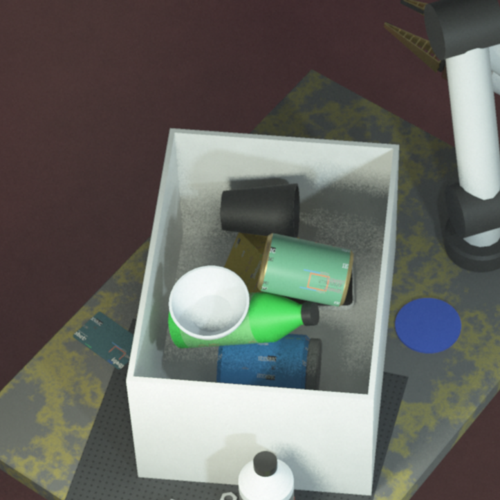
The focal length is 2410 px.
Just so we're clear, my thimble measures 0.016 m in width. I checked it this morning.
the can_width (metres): 0.07
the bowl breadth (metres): 0.1
